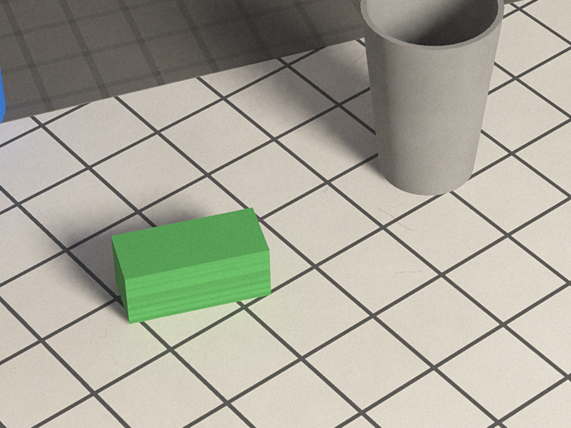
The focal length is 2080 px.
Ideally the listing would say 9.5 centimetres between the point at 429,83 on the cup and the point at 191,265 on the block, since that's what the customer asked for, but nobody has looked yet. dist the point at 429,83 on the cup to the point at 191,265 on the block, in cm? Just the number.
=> 14.8
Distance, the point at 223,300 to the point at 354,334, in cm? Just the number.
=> 6.8
